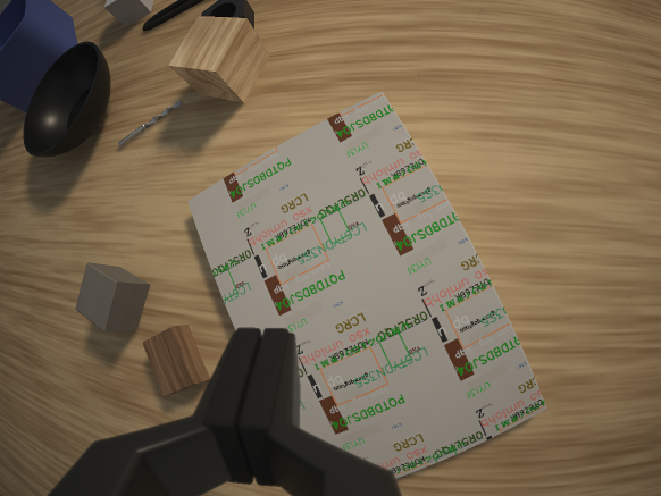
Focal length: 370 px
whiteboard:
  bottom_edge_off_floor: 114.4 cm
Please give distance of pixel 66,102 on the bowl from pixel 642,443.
Close to 55.5 cm.
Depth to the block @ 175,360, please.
About 20.7 cm.
